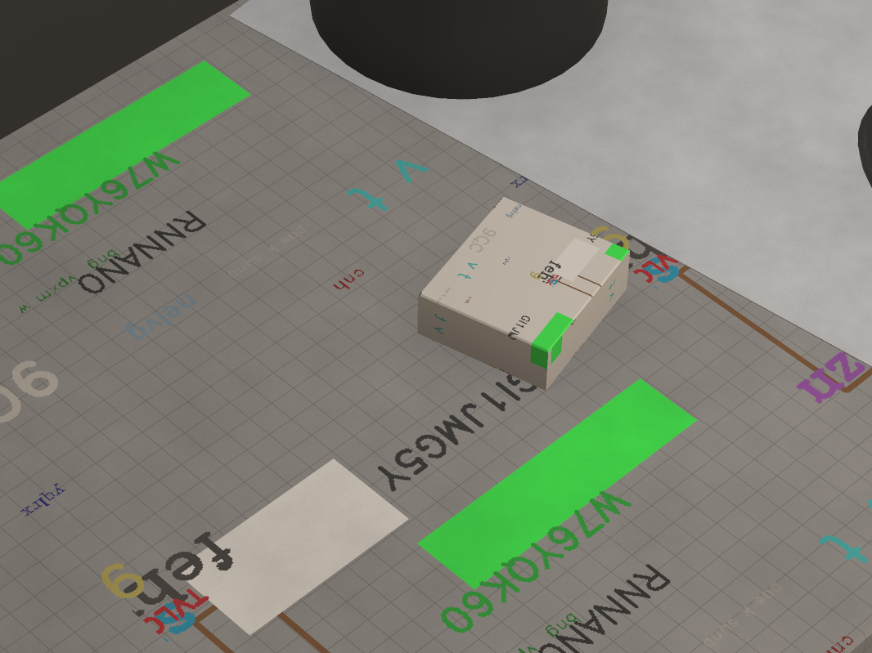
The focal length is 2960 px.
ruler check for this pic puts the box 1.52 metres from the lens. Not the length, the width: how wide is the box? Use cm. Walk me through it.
Depth ~ 152.0 cm (given)
Edge pixels: (449, 258), (597, 324)
Size in the image = sqrt((597 - 449)**2 + (324 - 258)**2) = 162 px
True size = depth * size in the image / focal length = 152.0 * 162 / 2960 = 8.3 cm
